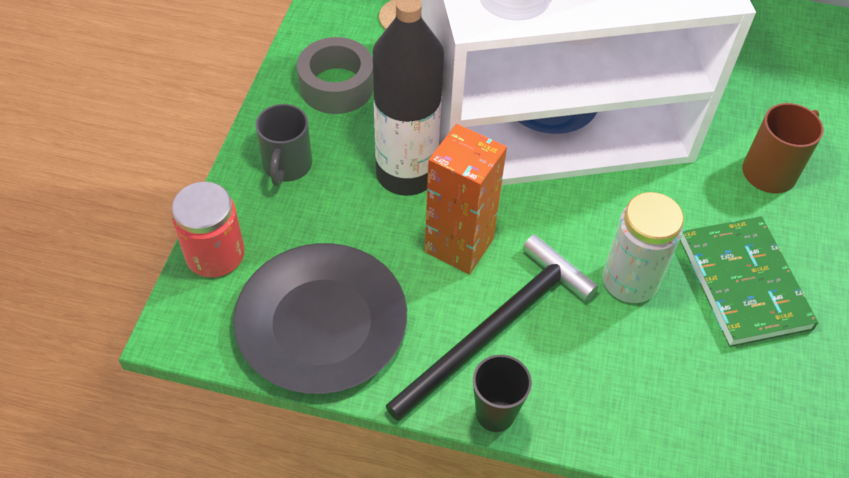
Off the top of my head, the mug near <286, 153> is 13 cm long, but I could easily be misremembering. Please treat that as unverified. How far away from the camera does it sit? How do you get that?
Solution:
Real span ≈ 10.8 cm
Edges: (278, 104), (292, 180)
Span in the image = √((292 − 278)² + (180 − 104)²) = 77 px
Focal length ≈ 950 px
Distance from the camera = focal length × real span ÷ span in the image = 950 × 10.8 ÷ 77 = 133.2 cm
